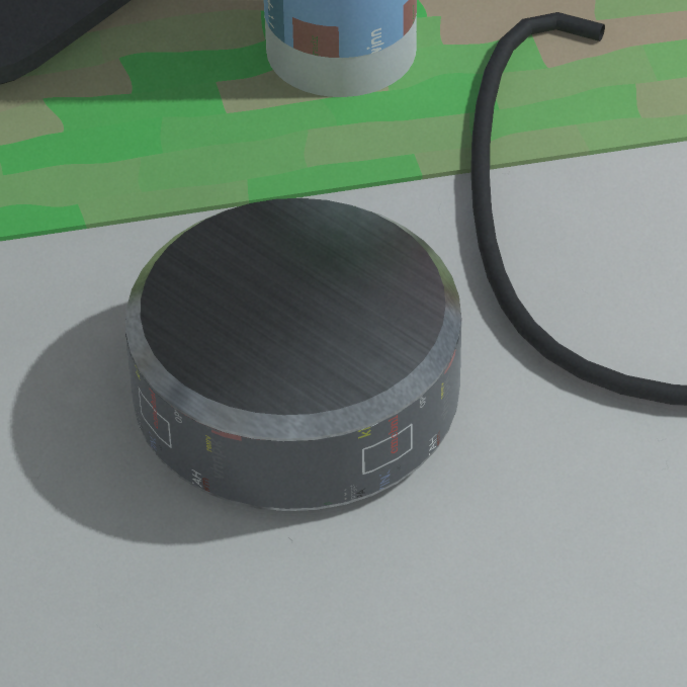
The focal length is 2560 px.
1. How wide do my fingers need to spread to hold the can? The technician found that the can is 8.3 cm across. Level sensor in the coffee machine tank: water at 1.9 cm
8.3 cm
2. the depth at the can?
around 63.5 cm
